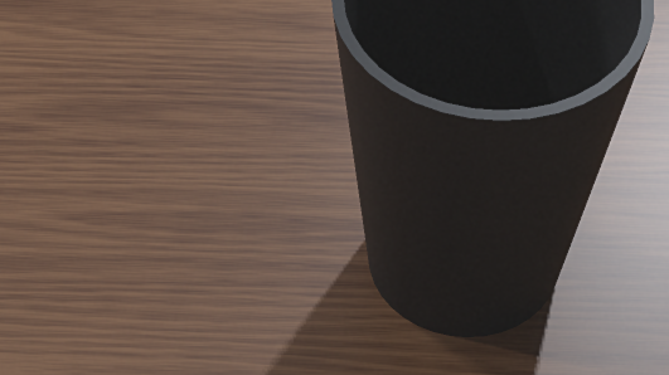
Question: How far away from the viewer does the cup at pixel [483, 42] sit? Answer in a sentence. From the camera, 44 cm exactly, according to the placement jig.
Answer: The camera is separated from the cup at pixel [483, 42] by 44 cm.

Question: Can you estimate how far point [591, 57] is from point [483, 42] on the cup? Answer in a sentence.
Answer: Measured in 3D, the distance from point [483, 42] on the cup to point [591, 57] is 3 cm.

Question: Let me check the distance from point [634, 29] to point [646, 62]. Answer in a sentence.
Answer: A string stretched from point [634, 29] to point [646, 62] would measure 11 cm.

